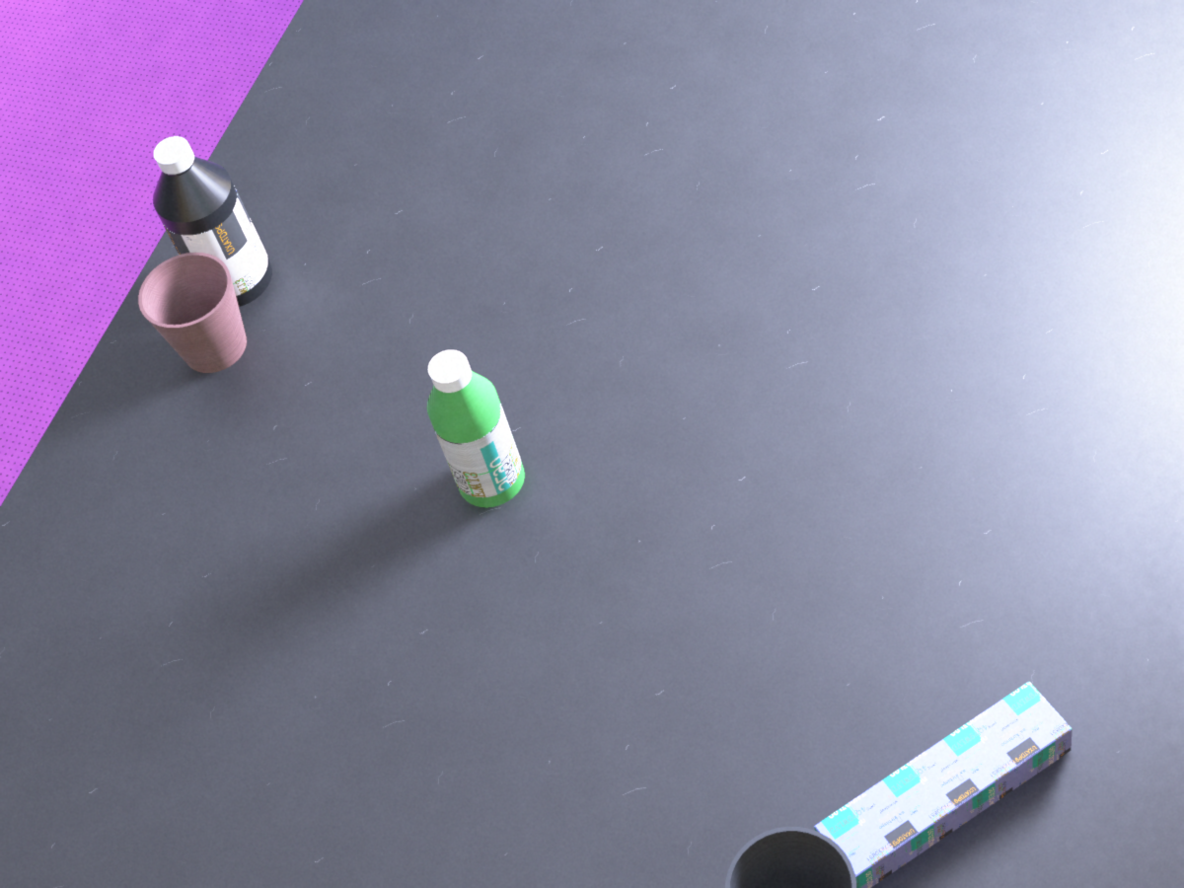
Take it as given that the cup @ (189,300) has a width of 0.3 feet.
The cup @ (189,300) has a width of 0.3 feet.
